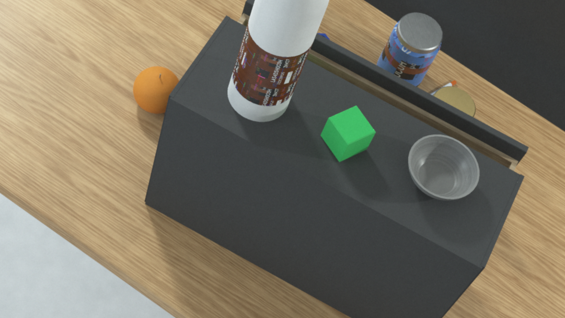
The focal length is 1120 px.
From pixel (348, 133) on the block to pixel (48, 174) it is 0.54 m.
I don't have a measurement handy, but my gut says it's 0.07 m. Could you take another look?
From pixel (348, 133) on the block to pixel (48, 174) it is 0.54 m.
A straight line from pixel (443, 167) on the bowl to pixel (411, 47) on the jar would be 0.4 m long.
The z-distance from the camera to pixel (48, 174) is 1.79 m.
